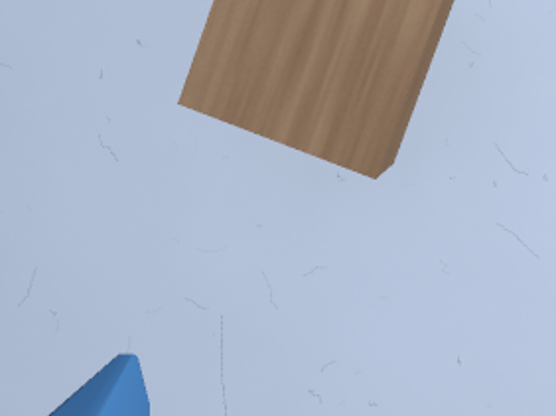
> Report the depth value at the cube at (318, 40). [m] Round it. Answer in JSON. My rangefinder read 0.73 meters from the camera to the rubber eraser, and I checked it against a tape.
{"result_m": 0.17}
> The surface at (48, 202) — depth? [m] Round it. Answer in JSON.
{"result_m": 0.24}
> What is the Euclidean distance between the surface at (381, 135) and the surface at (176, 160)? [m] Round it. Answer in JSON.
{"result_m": 0.08}
